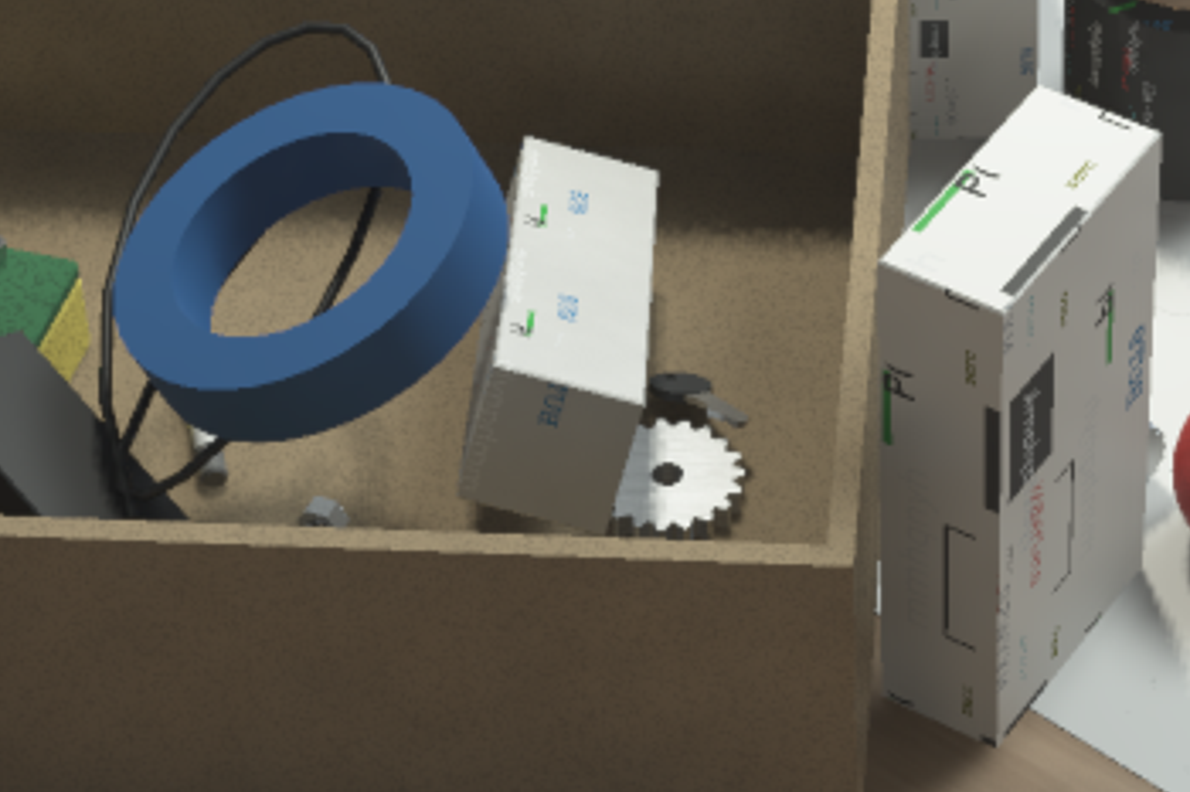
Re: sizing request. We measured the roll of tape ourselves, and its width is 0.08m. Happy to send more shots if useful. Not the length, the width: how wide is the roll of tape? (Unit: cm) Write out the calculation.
Real span = 8.0 cm, as given
There's nothing to calculate: the width is 8.0 cm.
